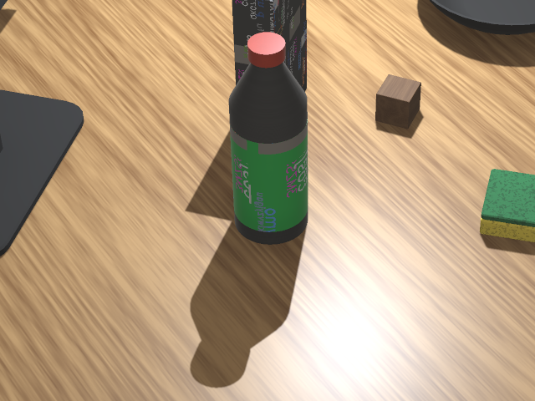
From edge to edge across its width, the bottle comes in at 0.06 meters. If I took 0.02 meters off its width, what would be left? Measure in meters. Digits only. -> 0.04
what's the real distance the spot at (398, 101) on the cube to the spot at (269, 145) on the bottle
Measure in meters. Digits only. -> 0.2
